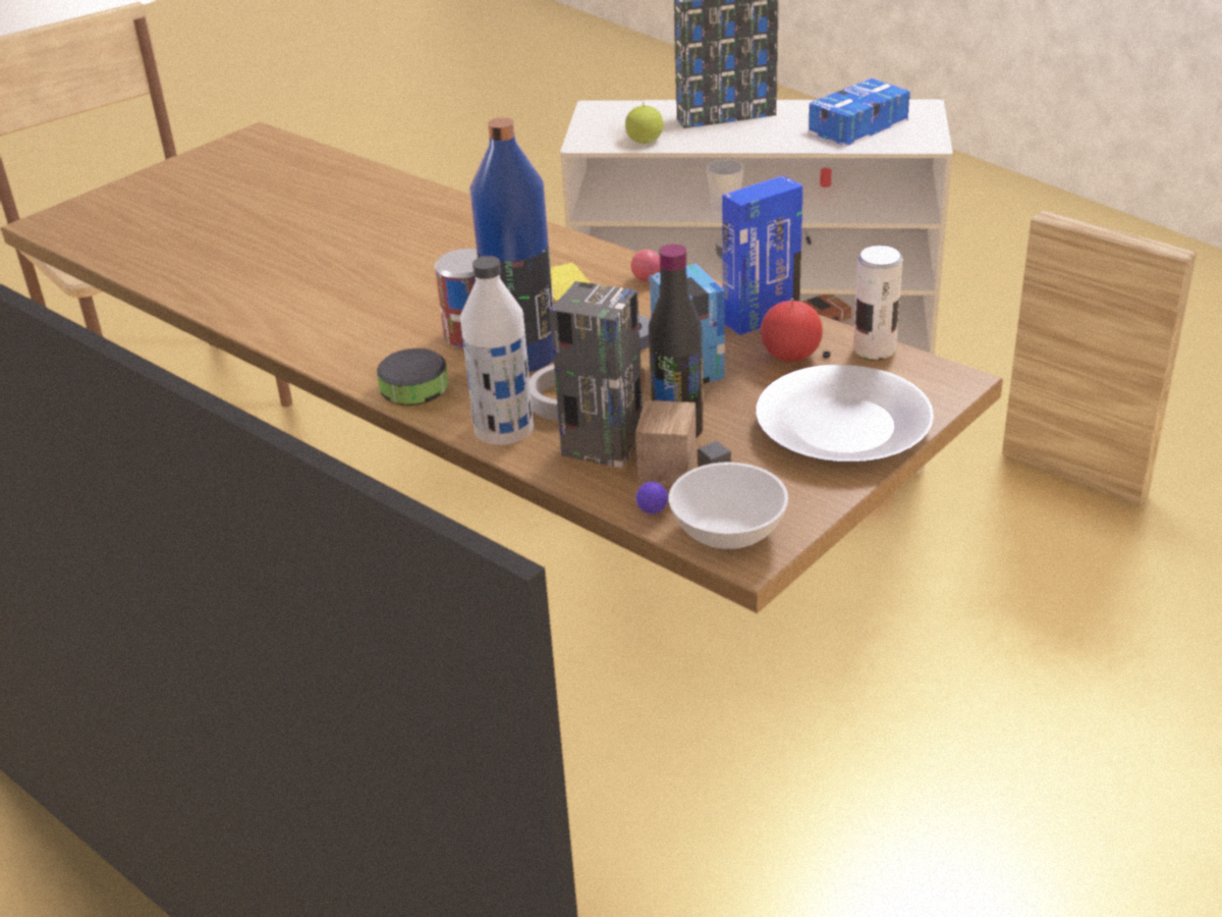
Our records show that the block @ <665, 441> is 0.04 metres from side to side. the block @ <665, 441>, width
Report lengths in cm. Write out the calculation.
Physical size ≈ 4.0 cm (from the question)
There's nothing to calculate: the width is 4.0 cm.
